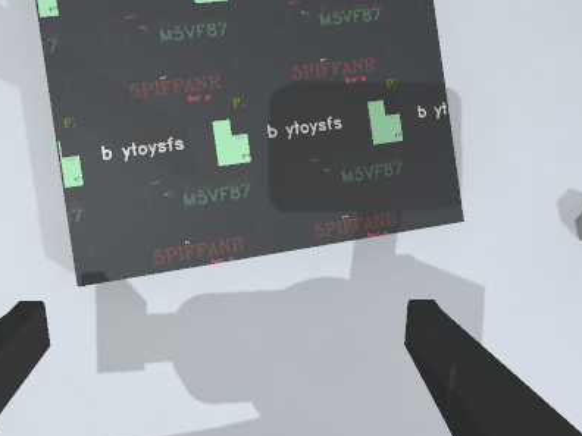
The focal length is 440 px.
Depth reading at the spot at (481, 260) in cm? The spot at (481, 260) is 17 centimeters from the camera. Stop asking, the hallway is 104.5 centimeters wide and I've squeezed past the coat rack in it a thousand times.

17 centimeters

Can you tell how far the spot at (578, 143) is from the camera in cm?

17.5 centimeters

